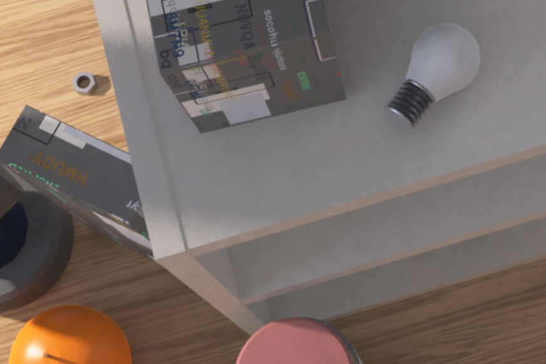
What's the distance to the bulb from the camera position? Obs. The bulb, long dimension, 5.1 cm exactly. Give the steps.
True size ≈ 5.1 cm (from the question)
Endpoints: (409, 130), (461, 26)
Size in pixels = √((461 - 409)² + (130 - 26)²) = 116 px
Focal length ≈ 1020 px
Depth = focal length · true size / size in pixels = 1020 · 5.1 / 116 = 44.8 cm
